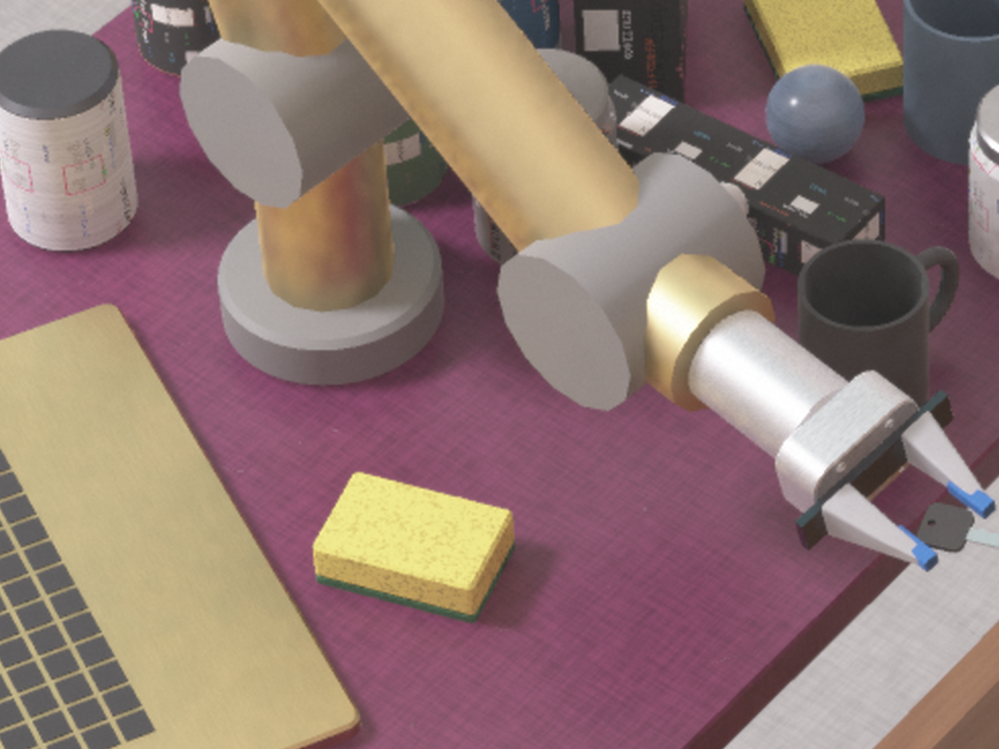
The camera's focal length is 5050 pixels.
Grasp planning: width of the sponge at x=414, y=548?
About 6 centimeters.
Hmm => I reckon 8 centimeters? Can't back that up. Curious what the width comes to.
About 6 centimeters.
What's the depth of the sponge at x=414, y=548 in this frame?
About 265 centimeters.
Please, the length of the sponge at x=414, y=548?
About 10 centimeters.
